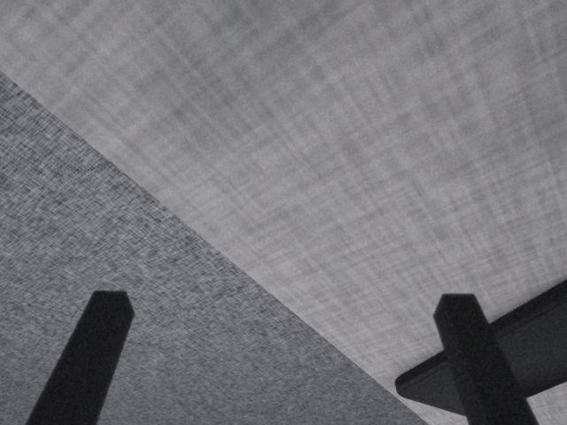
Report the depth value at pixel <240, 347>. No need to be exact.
The range from the camera to pixel <240, 347> is 1.49 m.
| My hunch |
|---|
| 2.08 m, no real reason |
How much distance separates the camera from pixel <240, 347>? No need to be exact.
The camera sees pixel <240, 347> at a depth of 1.49 m.
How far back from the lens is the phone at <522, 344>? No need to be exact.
The depth of the phone at <522, 344> is 0.19 m.
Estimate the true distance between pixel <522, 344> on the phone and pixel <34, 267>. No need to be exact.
The direct distance between pixel <522, 344> on the phone and pixel <34, 267> works out to 1.32 m.
